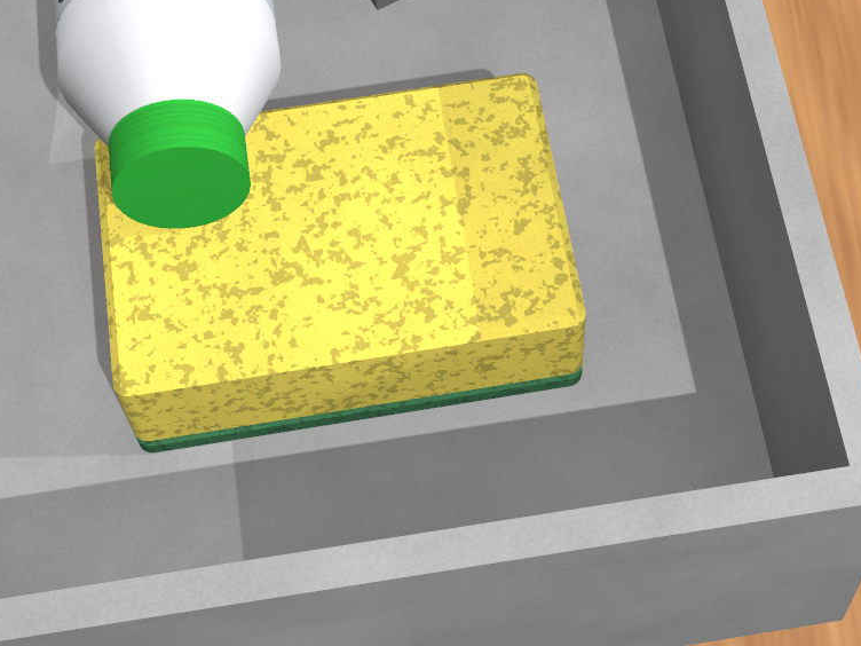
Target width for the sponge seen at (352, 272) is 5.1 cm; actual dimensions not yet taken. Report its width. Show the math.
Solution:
Distance from the camera ≈ 42.4 cm
Opposite edges: (107, 298), (567, 224)
Apparent span = √((567 − 107)² + (298 − 224)²) = 466 px
Focal length ≈ 1890 px
Real span = distance from the camera × apparent span ÷ focal length = 42.4 × 466 ÷ 1890 = 10.5 cm
